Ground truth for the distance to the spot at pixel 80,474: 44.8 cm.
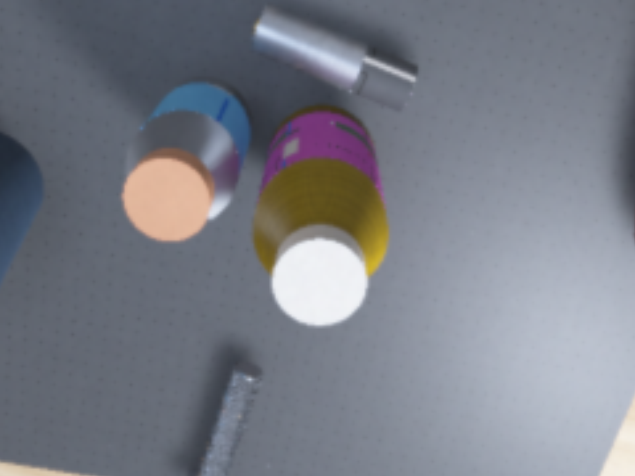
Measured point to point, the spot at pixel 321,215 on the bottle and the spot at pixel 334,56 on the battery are 9.9 cm apart.
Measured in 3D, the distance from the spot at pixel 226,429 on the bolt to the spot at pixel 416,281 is 11.9 cm.
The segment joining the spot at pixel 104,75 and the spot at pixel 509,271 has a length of 20.3 cm.
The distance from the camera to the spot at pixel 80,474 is 44.8 cm.
